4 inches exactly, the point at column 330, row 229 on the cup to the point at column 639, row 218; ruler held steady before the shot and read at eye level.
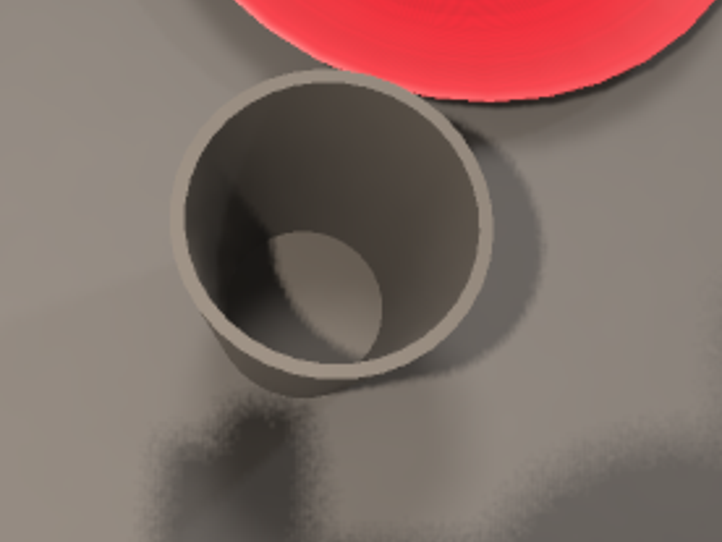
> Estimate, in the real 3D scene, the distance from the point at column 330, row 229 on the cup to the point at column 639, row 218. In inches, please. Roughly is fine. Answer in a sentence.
It comes to 4 inches.
